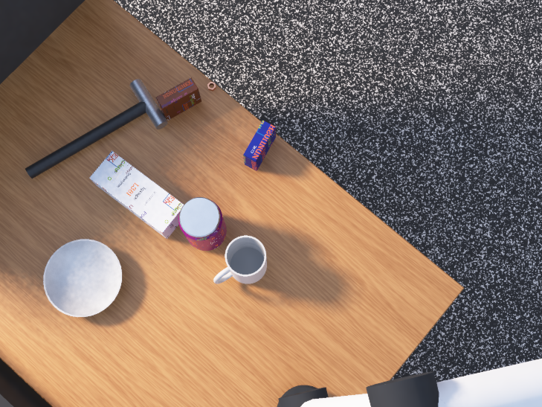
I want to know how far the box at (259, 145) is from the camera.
1.44 metres

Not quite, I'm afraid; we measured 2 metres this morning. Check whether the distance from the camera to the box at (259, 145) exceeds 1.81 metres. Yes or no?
yes

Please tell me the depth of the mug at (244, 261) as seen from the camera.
2.02 metres

